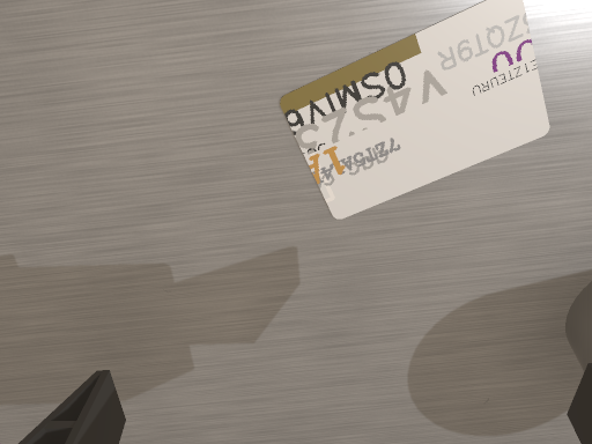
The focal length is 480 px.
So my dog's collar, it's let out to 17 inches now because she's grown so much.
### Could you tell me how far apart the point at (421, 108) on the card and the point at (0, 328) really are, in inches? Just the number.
8

